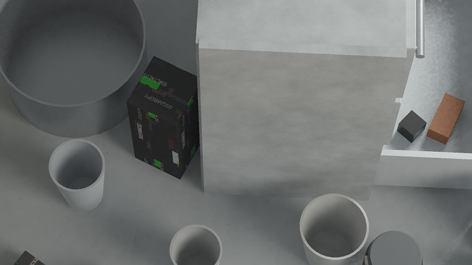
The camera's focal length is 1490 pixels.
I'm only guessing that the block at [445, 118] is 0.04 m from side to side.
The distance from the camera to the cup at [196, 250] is 1.91 m.
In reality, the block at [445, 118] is 0.03 m wide.
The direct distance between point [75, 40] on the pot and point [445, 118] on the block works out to 0.52 m.
